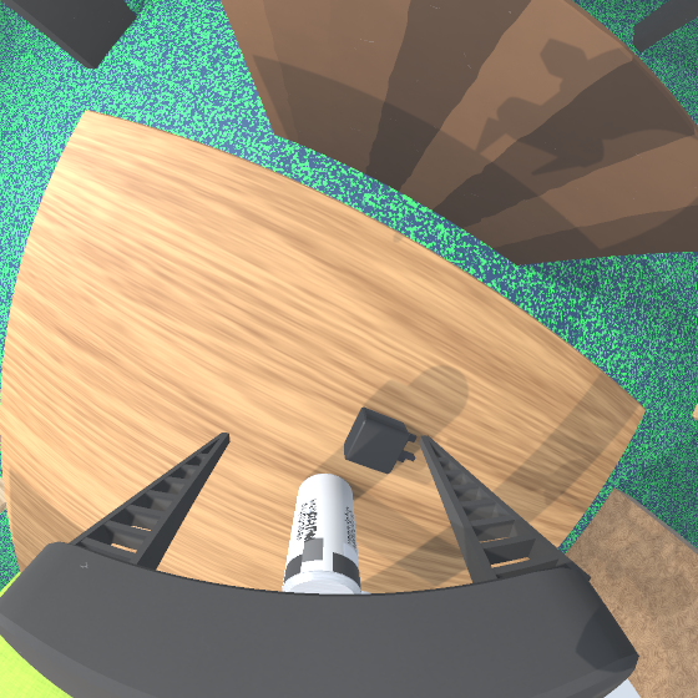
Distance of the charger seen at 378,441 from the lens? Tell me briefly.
About 0.264 metres.
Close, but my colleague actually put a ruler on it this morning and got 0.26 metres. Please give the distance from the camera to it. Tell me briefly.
The stated value is 0.26 metres.
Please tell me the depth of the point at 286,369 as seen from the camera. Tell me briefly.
Depth: 0.281 metres.
